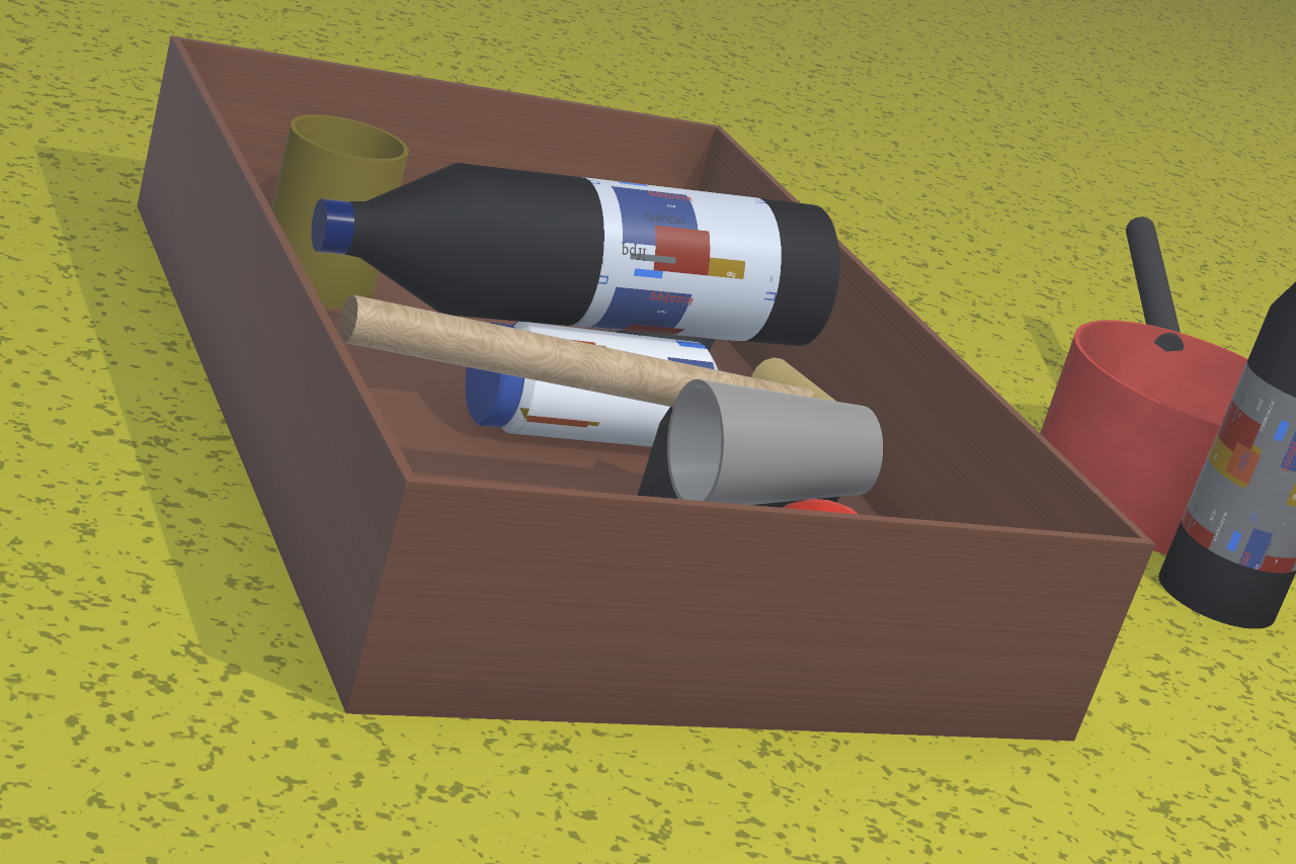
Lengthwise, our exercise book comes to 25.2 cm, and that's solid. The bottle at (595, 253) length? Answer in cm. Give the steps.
Depth ≈ 132.2 cm
Edge pixels: (311, 222), (837, 283)
Size in pixels = sqrt((837 - 311)^2 + (283 - 222)^2) = 530 px
Focal length ≈ 2270 px
Real size = depth * size in pixels / focal length = 132.2 * 530 / 2270 = 30.9 cm
